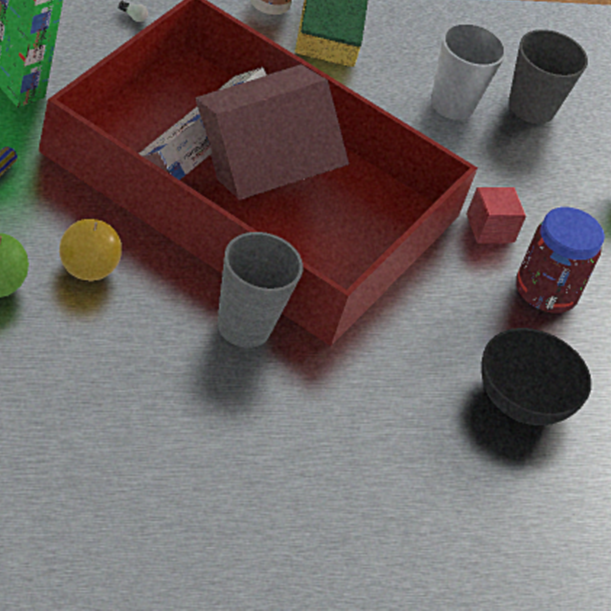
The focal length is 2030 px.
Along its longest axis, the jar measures 0.4 feet.
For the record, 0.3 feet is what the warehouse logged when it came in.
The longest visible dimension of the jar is 0.3 feet.
